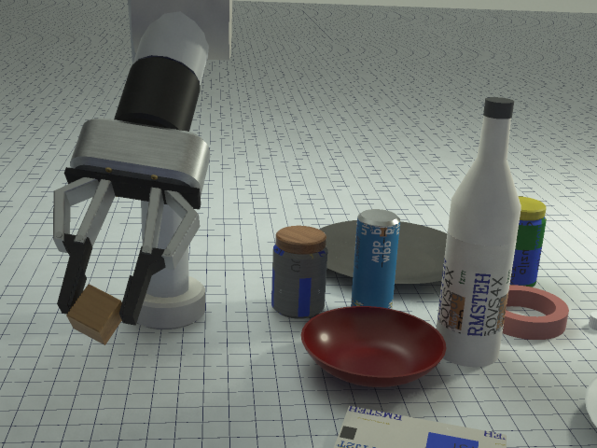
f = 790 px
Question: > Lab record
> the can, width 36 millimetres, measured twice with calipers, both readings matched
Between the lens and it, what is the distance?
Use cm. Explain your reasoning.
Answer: Real size = 3.6 cm (your figure)
Edges: (355, 256), (396, 259)
Apparent size = √((396 − 355)² + (259 − 256)²) = 41 px
Distance = focal length × real size ÷ apparent size = 790 × 3.6 ÷ 41 = 69.4 cm
